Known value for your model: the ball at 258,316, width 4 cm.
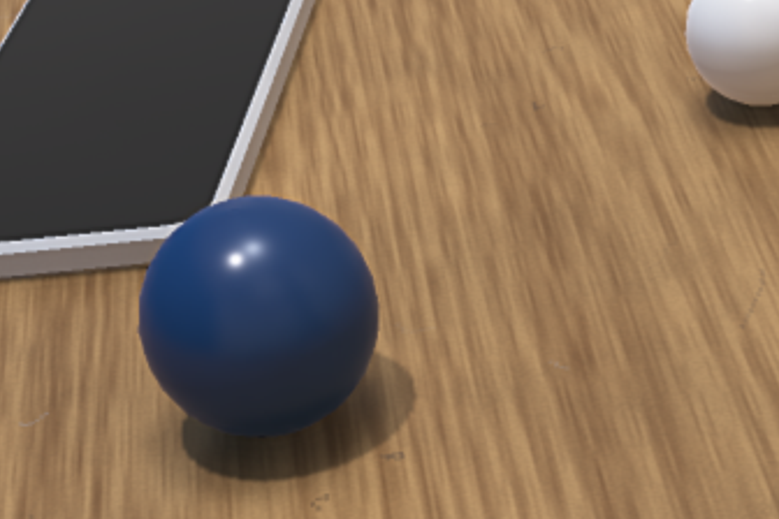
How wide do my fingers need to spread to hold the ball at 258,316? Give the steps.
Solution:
Physical span = 4.0 cm (given)
Answer: 4.0 cm
